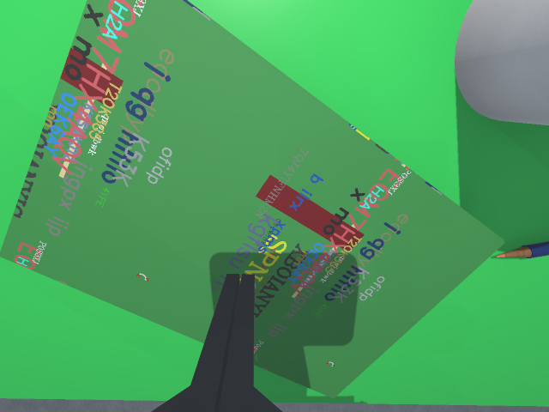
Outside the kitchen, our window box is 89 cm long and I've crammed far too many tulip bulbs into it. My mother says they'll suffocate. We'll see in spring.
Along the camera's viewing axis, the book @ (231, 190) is 12.1 cm out.
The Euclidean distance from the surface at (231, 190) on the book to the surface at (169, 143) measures 3.3 cm.
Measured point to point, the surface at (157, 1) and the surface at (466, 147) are 16.1 cm apart.
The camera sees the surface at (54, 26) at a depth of 11.9 cm.
